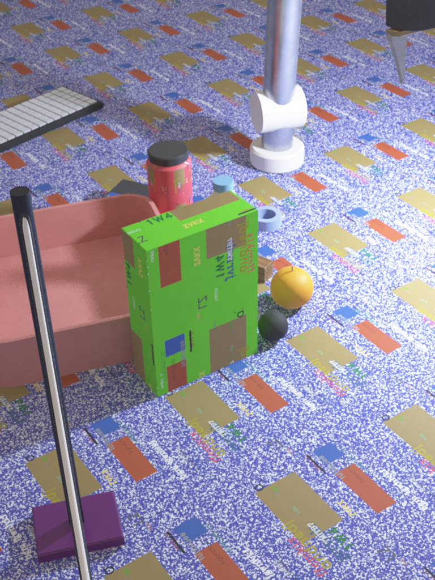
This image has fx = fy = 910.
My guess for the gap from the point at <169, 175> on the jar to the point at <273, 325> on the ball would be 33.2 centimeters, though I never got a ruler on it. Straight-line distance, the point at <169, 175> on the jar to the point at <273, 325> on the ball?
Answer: about 31.6 centimeters
